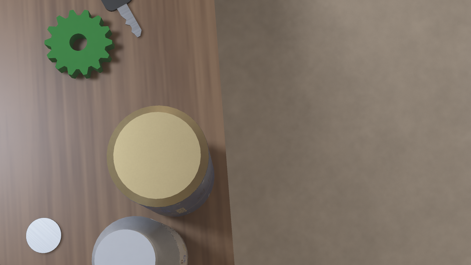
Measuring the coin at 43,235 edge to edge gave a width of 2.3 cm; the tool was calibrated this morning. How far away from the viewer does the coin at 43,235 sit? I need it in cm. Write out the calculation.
Actual size = 2.3 cm, as given
Edges: (25, 235), (61, 235)
Size in pixels = 61 - 25 = 36 px
Focal length: about 920 px
Depth = focal length * actual size / size in pixels = 920 * 2.3 / 36 = 58.8 cm
